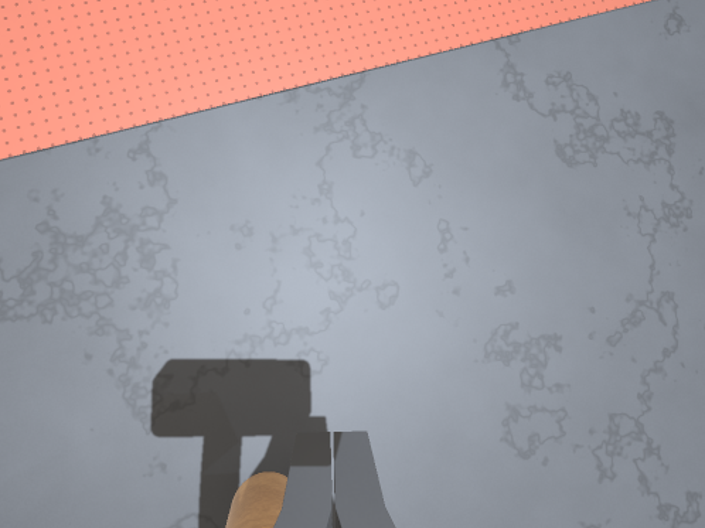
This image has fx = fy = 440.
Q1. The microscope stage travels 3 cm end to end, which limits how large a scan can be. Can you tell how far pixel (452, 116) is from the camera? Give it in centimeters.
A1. 22 cm

